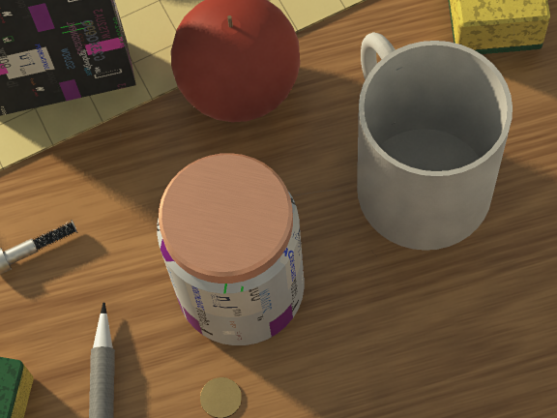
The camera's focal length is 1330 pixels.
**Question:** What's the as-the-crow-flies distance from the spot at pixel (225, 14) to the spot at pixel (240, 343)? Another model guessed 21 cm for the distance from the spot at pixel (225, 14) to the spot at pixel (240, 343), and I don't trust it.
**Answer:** 20.5 cm

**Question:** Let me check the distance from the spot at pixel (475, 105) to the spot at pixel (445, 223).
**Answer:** 7.6 cm

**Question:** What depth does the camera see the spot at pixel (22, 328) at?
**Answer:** 84.1 cm

